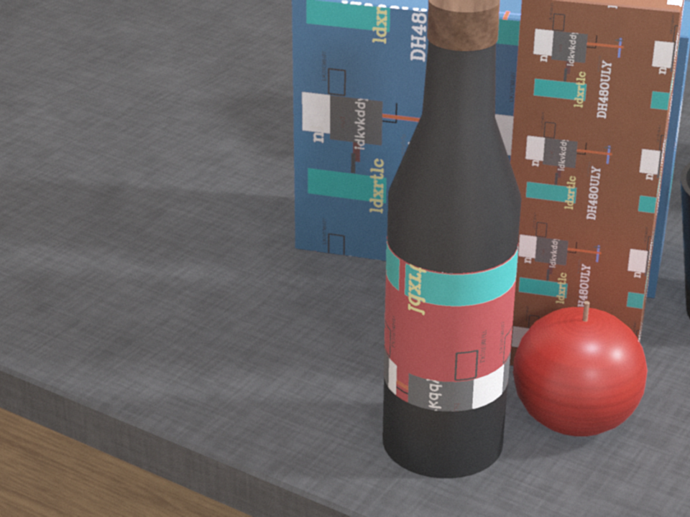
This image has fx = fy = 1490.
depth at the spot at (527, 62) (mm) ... 707
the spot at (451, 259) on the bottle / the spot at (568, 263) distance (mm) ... 123
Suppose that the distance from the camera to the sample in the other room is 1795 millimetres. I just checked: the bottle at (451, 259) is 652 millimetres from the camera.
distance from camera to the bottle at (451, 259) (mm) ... 652
